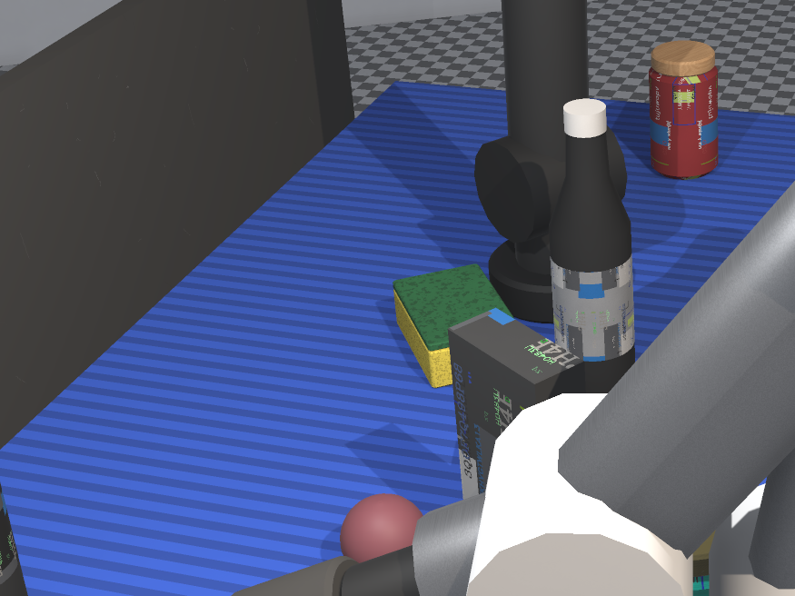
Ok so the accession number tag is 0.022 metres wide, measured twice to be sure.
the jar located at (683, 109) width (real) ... 0.063 metres
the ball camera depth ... 1.066 metres
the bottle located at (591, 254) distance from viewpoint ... 1.212 metres
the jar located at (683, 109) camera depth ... 1.575 metres
